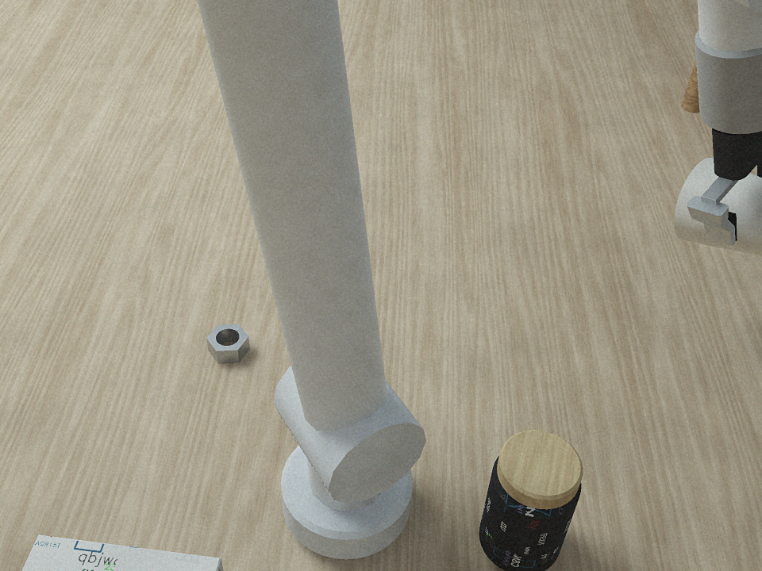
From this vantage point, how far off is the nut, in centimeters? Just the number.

74.3

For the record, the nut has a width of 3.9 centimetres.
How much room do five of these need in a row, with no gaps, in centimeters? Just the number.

19.5

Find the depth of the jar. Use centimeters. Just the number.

60

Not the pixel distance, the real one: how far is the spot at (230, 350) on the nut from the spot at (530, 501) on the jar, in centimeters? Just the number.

33.6

